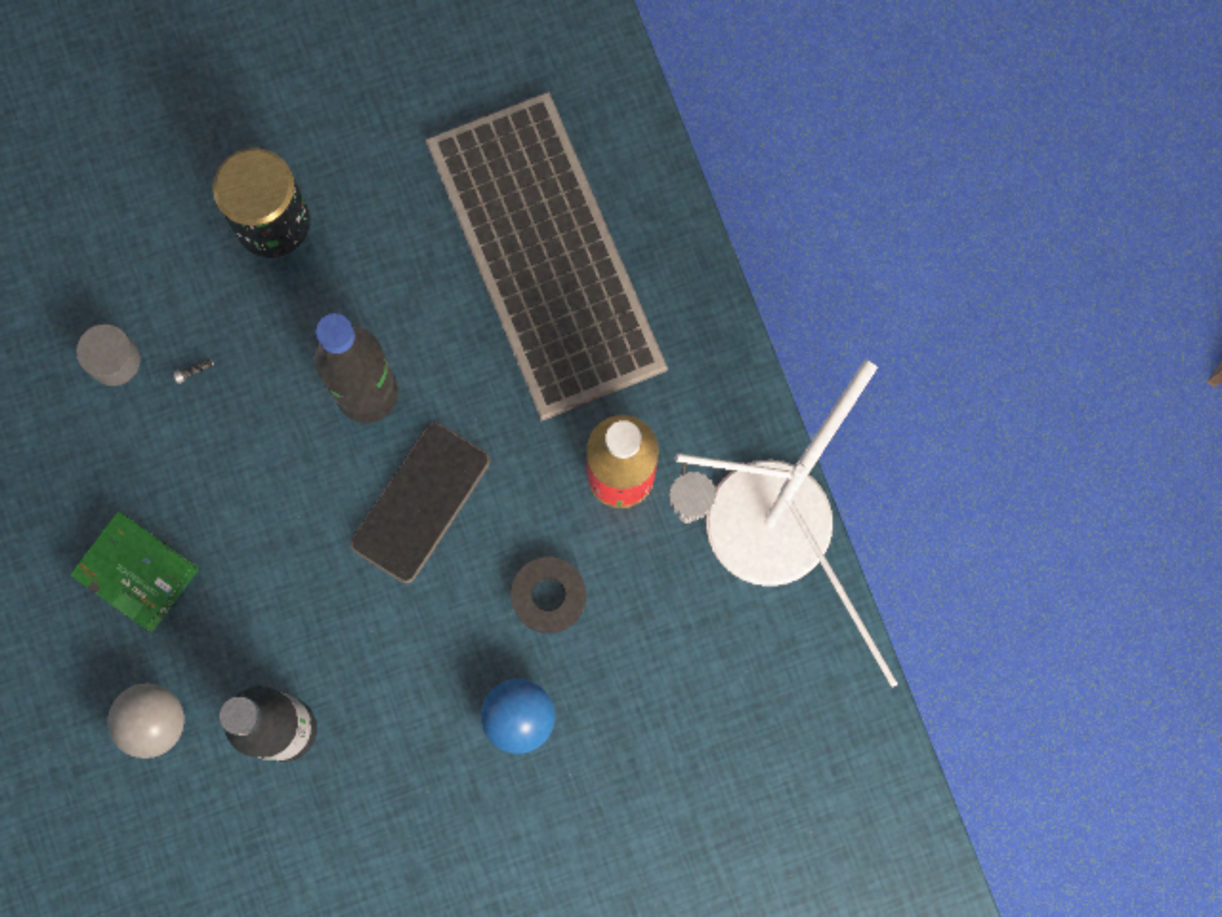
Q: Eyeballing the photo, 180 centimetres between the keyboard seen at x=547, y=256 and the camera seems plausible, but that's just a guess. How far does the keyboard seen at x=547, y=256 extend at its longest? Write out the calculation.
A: Depth: about 181.7 cm
Opposite edges: (488, 115), (604, 394)
Apparent span = sqrt((604 - 488)^2 + (394 - 115)^2) = 302 px
Focal length: about 1890 px
True span = depth * apparent span / focal length = 181.7 * 302 / 1890 = 29.0 cm
